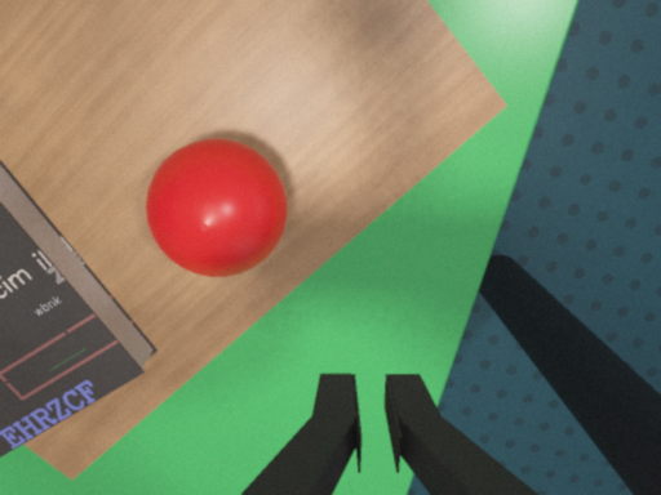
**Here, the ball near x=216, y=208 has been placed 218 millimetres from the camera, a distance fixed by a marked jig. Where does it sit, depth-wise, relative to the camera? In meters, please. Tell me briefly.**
The camera sees the ball near x=216, y=208 at a depth of 0.218 metres.

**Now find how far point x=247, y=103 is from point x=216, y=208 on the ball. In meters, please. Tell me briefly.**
The straight-line distance between point x=216, y=208 on the ball and point x=247, y=103 is 0.077 metres.

